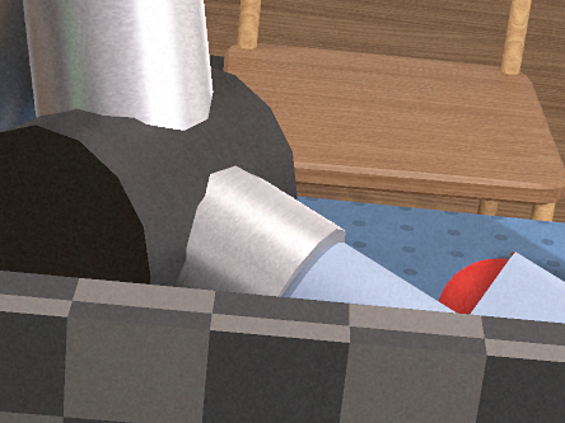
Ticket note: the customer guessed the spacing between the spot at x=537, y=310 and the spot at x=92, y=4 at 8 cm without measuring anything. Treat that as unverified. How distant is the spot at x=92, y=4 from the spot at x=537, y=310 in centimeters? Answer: 18.4 cm
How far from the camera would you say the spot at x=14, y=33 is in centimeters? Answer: 61.2 cm
